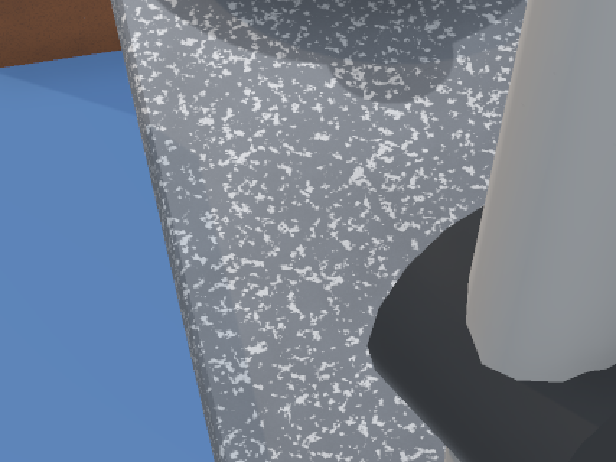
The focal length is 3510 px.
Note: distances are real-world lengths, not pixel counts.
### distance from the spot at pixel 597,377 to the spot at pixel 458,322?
about 5.5 centimeters

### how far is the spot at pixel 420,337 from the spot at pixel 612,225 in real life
about 11.4 centimeters

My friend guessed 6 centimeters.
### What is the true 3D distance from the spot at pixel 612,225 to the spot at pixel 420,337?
about 11.4 centimeters

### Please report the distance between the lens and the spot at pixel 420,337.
about 122.1 centimeters

